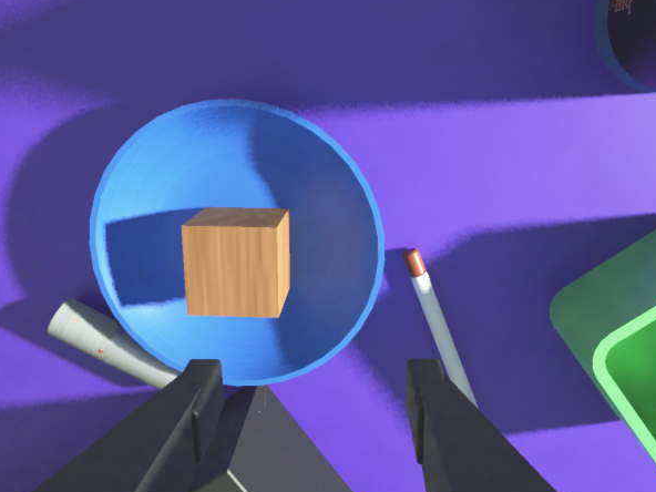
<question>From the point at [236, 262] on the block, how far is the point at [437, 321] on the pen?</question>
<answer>About 10.8 centimetres</answer>
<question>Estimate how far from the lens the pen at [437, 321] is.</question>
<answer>About 28.5 centimetres</answer>
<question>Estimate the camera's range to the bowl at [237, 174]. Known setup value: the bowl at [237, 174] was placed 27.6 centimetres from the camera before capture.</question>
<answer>27.6 centimetres</answer>
